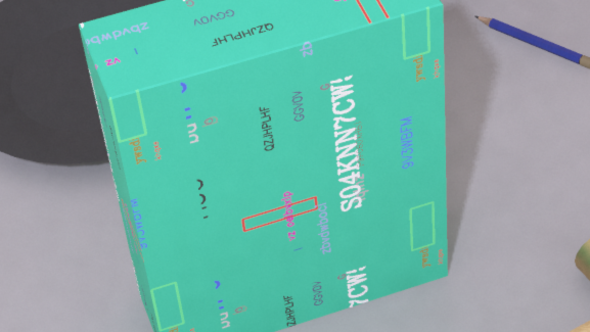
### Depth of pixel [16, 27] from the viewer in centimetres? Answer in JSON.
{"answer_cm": 118.8}

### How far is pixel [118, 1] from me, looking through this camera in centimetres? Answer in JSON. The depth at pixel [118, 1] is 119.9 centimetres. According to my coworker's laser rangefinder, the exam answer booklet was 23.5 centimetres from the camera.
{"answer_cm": 119.9}

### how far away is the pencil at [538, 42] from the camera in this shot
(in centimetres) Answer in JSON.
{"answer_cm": 114.7}

